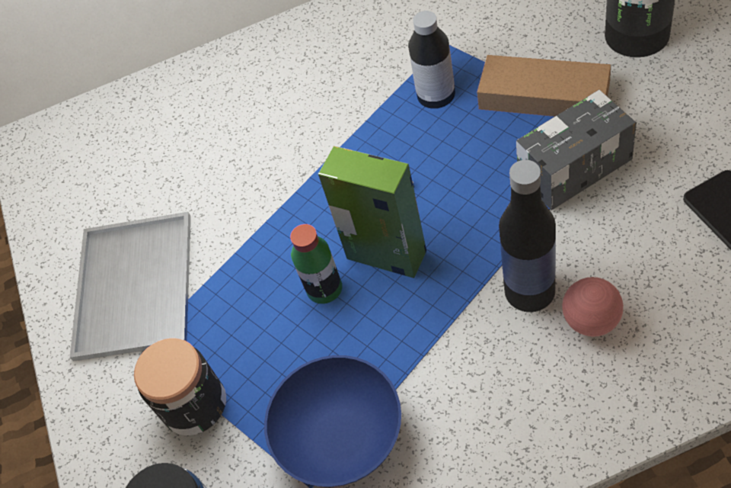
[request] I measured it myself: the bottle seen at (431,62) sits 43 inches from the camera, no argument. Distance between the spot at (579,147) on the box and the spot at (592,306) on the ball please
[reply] 7.4 inches
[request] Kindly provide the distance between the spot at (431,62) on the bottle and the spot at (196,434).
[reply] 19.4 inches
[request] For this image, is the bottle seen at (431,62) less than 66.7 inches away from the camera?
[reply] yes
